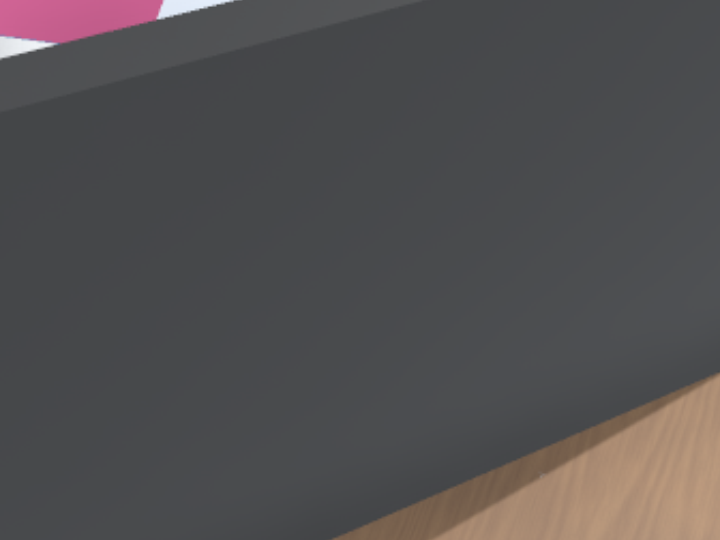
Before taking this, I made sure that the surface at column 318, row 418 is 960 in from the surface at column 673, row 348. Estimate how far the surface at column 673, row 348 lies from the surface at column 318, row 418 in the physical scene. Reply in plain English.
Roughly 5.1 in. The 960 in figure must have the wrong number or unit.
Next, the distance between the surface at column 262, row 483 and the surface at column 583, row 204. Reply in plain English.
Looks like 3.4 in.
